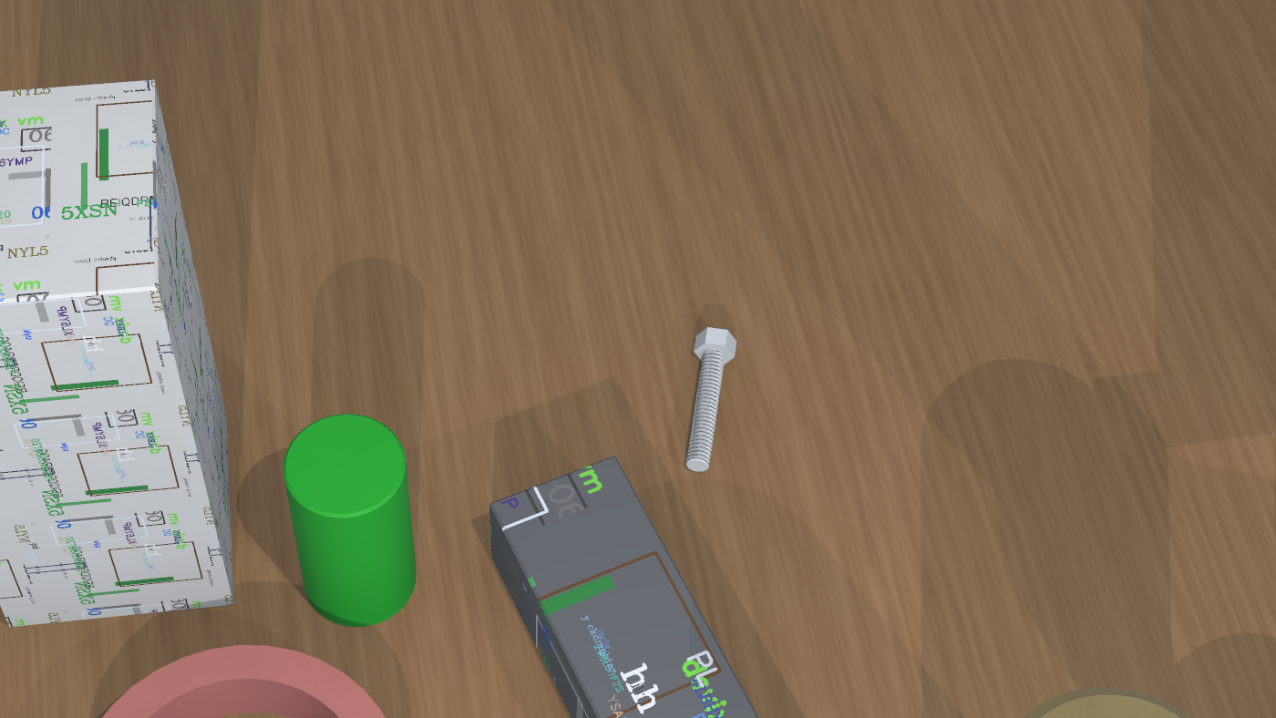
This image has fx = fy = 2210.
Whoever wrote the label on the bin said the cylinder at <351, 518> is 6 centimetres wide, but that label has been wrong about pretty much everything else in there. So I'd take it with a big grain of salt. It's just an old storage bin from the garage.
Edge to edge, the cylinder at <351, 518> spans 4 centimetres.
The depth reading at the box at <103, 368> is 60 centimetres.
